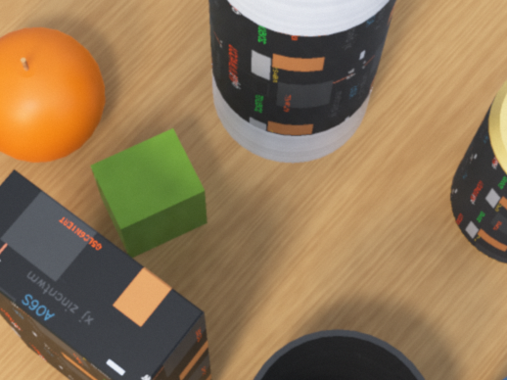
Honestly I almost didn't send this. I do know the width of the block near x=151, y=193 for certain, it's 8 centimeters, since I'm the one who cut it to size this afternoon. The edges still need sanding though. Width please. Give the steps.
Actual size ≈ 8.0 cm (given)
So the width is 8.0 cm.
